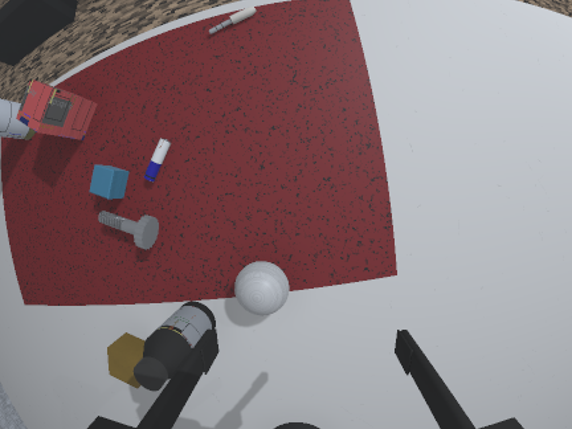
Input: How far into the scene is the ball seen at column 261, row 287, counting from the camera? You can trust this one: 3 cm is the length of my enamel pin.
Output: ~26.4 cm.
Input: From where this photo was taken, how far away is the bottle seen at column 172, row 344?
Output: ~23.6 cm.
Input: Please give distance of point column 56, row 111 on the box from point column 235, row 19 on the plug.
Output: ~24.2 cm.
